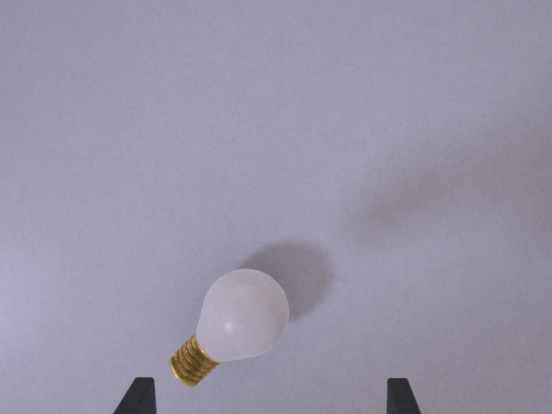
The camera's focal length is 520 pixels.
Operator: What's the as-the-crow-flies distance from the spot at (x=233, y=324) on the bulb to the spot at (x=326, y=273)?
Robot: 5.3 cm.
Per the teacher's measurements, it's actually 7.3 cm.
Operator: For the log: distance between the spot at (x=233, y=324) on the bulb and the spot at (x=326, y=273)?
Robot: 7.3 cm.
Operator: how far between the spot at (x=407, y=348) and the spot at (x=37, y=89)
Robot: 27.5 cm.
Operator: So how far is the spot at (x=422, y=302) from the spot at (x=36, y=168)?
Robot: 25 cm.
